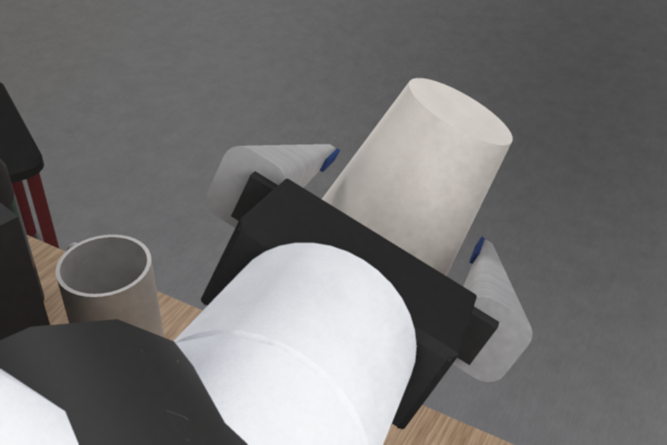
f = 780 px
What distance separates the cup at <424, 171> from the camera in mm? Estimated at 394 mm.
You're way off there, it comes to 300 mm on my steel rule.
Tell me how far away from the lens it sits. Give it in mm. According to the information above, 300 mm.
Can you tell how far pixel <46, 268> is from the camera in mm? The camera is 555 mm from pixel <46, 268>.
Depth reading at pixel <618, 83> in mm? That's 2165 mm.
